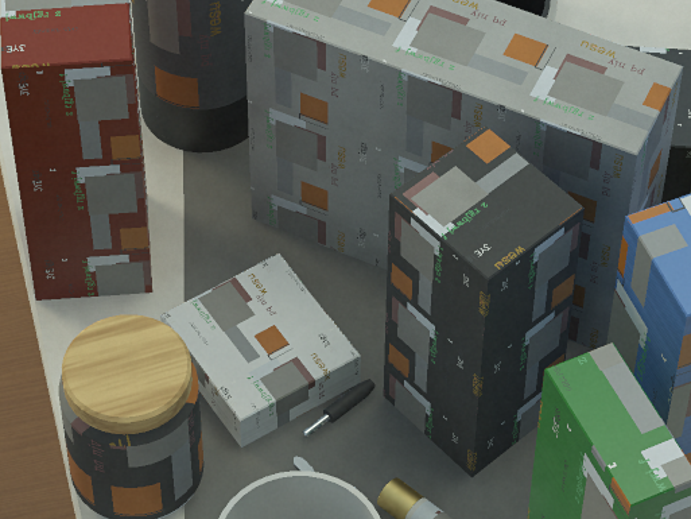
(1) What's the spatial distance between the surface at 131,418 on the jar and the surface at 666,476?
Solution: 0.28 meters
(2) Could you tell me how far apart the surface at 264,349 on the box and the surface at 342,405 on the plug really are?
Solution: 0.05 meters
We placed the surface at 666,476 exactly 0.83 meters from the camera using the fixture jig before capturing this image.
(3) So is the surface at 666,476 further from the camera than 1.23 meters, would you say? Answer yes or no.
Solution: no
